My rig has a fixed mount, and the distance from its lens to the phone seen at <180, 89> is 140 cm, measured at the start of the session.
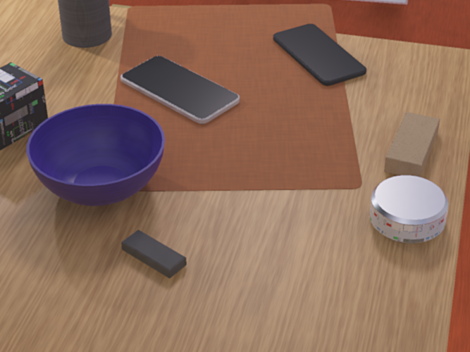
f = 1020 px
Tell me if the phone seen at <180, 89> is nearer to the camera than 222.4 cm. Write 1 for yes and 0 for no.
1

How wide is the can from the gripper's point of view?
8.5 cm

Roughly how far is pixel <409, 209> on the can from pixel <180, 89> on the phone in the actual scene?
39.5 cm

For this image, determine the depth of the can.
115.2 cm

